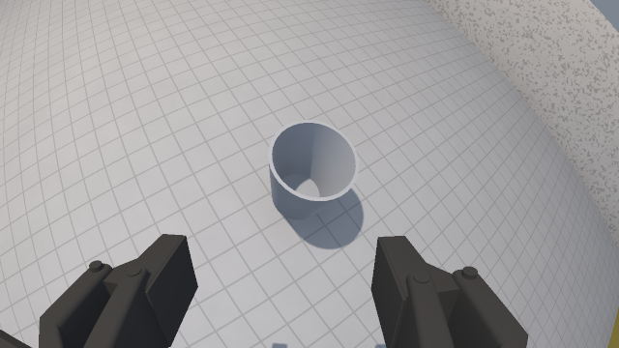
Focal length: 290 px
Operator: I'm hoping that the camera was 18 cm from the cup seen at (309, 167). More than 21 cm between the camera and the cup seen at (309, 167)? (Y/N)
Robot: Y
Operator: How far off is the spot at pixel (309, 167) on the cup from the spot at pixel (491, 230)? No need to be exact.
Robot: about 26 cm
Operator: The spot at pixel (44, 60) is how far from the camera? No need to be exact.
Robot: about 30 cm
